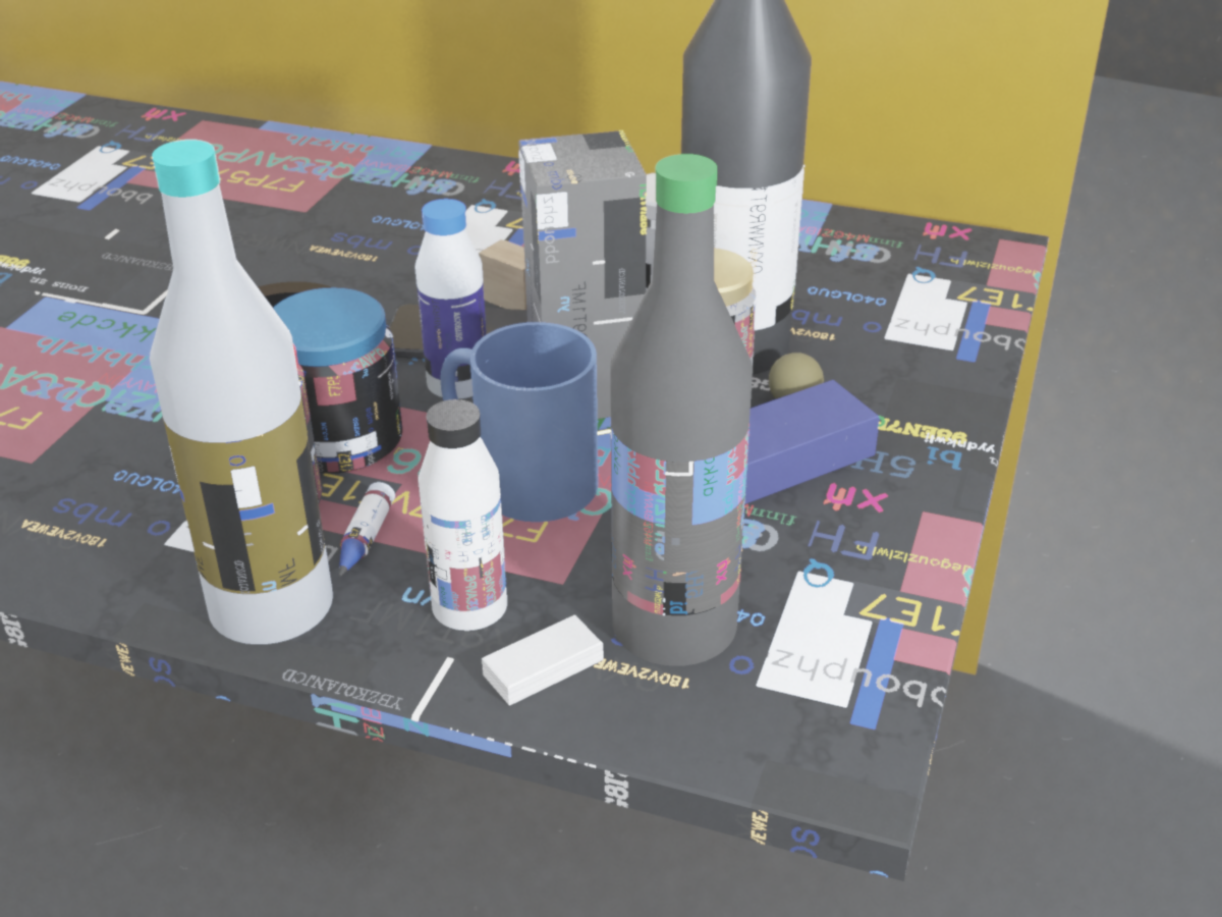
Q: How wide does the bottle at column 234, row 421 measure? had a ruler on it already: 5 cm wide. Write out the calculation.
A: True span ≈ 5.0 cm (your figure)
No estimate is needed, so the answer is 5.0 cm.
